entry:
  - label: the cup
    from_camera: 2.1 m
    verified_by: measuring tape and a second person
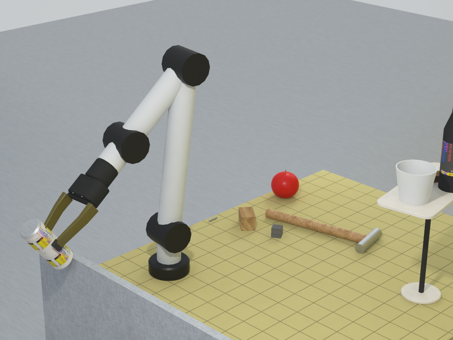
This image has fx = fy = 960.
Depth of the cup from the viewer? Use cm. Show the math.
Distance ≈ 210.0 cm, as given
No estimate is needed, so the answer is 210.0 cm.
